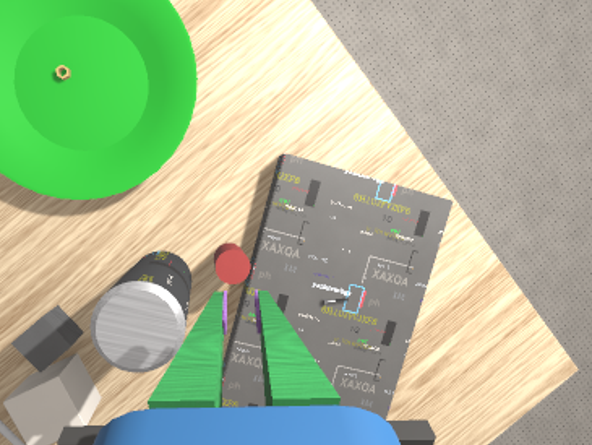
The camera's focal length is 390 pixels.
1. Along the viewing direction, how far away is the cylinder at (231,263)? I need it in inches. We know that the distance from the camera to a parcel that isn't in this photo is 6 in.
11.7
